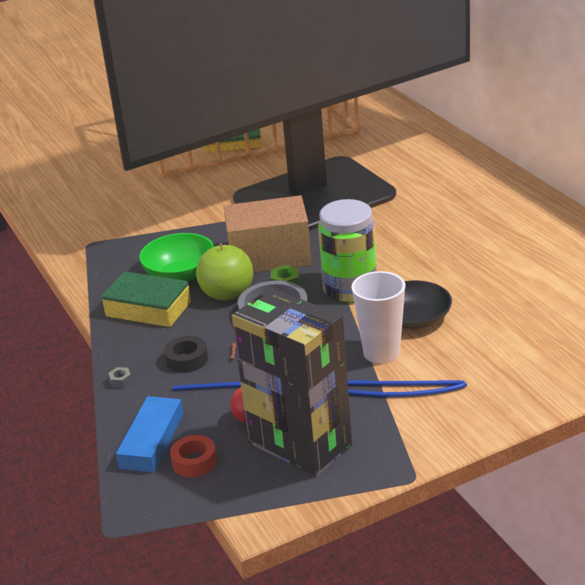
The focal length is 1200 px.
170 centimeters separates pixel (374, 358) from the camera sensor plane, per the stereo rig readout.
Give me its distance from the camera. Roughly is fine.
According to the information above, 170 centimeters.
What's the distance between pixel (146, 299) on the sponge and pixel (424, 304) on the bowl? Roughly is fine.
It comes to 42 centimeters.
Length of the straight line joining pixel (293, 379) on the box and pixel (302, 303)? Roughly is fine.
It comes to 10 centimeters.
